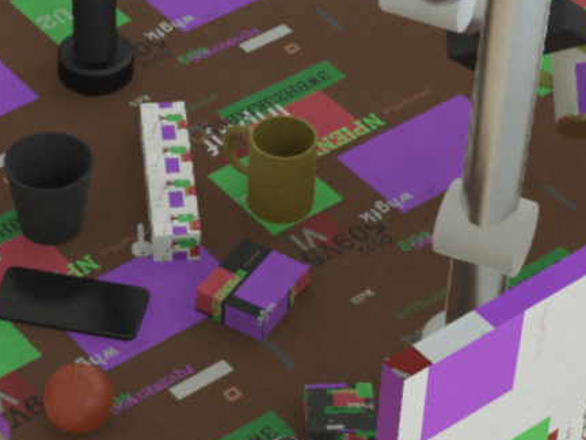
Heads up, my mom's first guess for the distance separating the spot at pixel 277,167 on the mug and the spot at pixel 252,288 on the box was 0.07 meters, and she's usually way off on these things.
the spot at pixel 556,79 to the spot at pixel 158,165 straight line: 0.4 meters
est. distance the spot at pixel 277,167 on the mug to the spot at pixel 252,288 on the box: 0.13 meters
